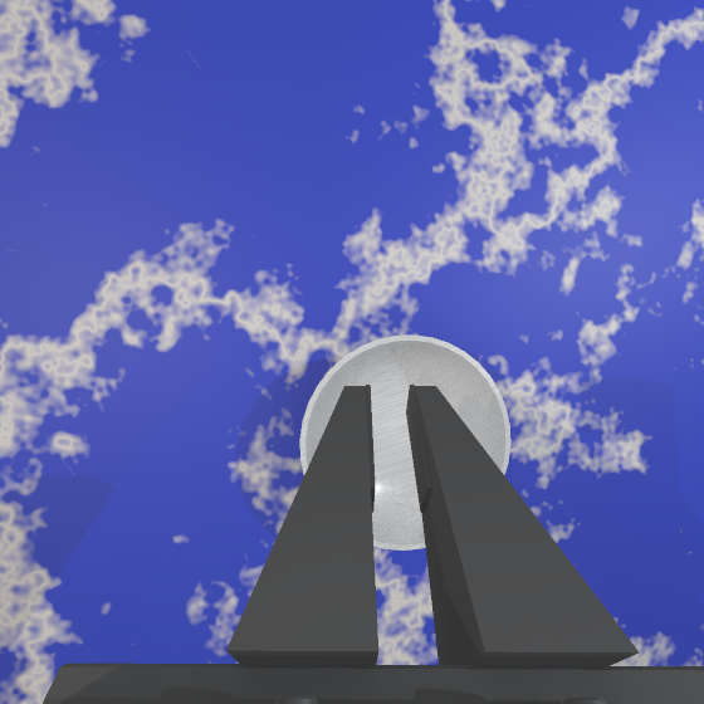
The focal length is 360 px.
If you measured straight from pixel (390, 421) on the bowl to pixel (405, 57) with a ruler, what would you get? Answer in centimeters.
22.8cm
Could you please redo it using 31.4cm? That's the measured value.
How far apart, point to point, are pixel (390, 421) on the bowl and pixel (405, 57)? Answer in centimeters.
31.4cm
